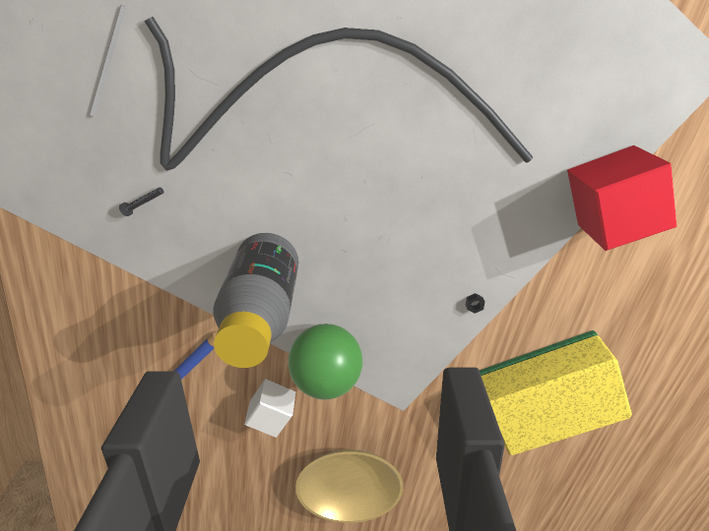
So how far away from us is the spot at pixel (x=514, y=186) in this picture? It's roughly 13.2 in from the lens.
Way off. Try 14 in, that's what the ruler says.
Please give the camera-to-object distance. 14 in, as you mentioned.
